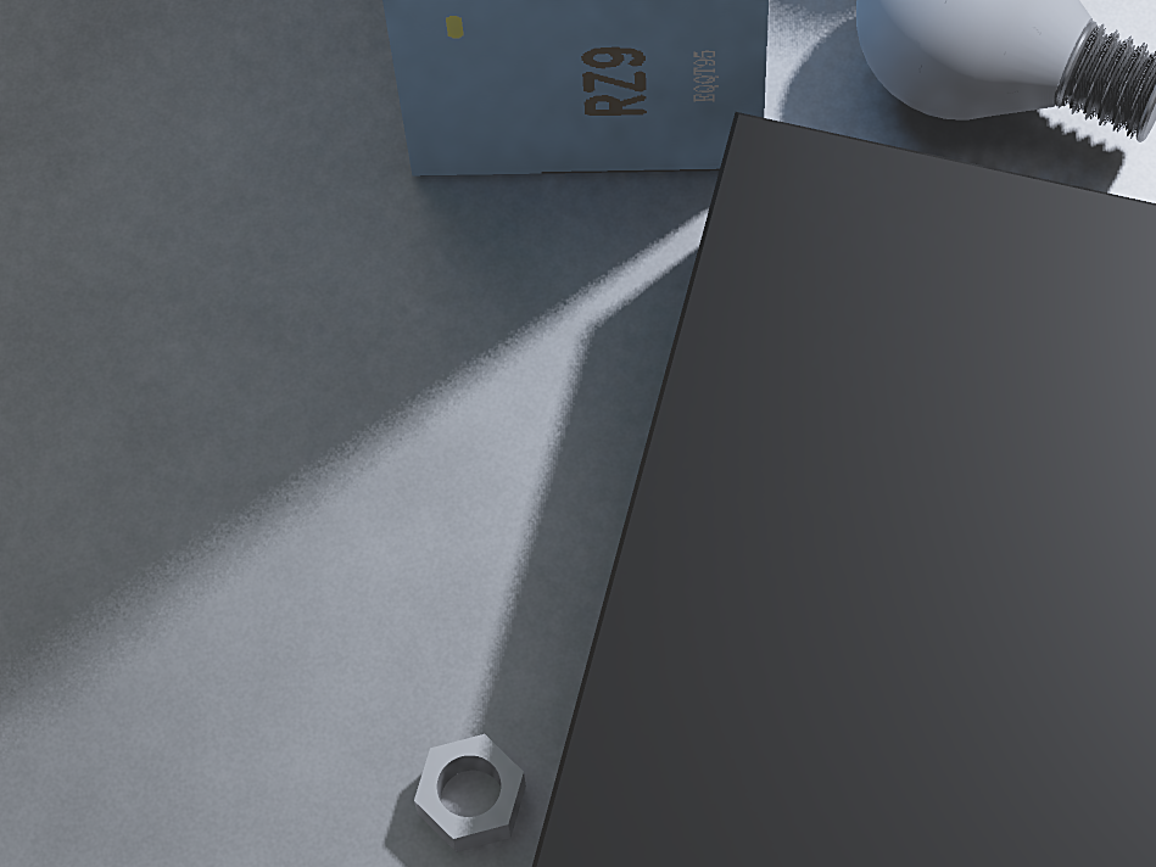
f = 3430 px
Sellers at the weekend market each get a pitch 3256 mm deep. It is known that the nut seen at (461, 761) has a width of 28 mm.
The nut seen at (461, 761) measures 28 mm across.
